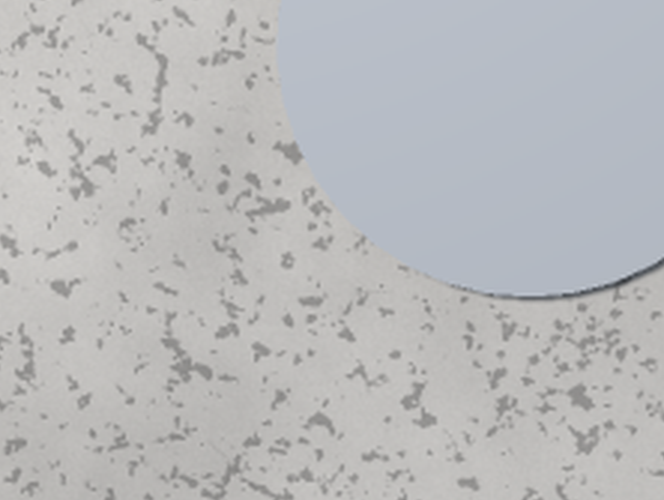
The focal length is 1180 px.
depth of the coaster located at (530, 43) 19.6 cm
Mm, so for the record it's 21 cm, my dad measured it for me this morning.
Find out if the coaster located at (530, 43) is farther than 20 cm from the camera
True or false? true
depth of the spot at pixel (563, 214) 21.7 cm
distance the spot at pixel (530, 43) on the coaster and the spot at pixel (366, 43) 3 cm
